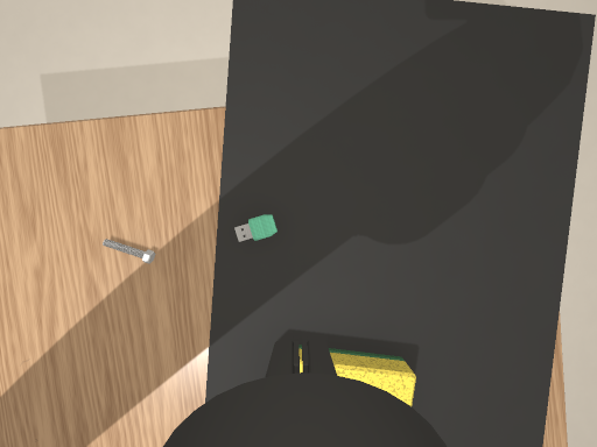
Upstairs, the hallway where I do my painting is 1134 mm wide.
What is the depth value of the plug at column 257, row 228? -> about 220 mm
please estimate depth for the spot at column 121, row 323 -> about 230 mm
